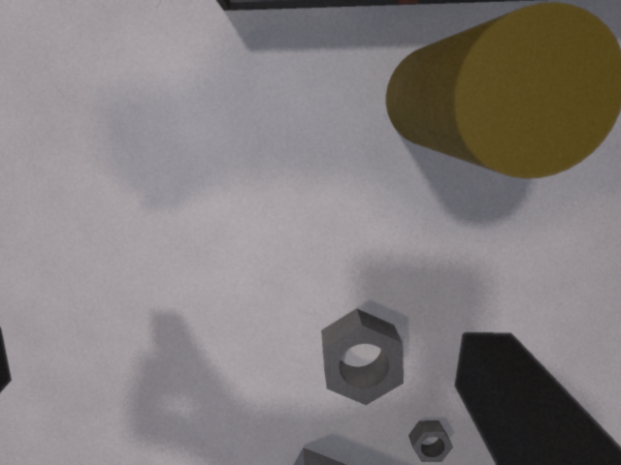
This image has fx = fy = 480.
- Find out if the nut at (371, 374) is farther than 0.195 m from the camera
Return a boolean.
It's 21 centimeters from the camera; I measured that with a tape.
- True
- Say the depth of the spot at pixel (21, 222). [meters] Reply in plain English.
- 0.194 m.
